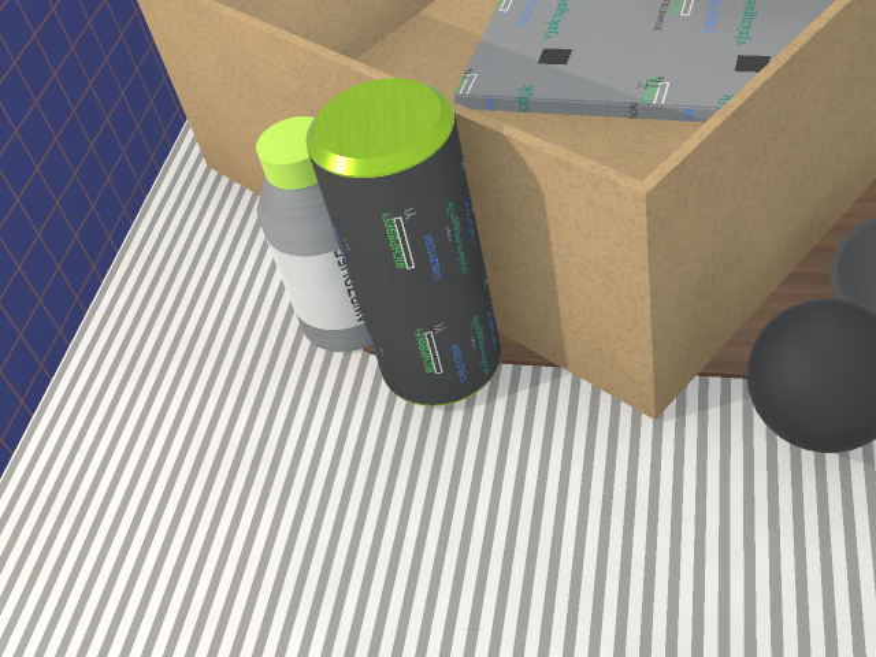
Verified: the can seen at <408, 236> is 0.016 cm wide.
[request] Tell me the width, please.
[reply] I think there's been a mix-up: it looks like 5.1 cm, not 0.016 cm.
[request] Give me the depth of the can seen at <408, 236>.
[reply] 38.3 cm
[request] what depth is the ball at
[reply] 37.4 cm
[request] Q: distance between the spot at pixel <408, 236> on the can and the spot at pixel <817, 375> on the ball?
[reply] 15 cm
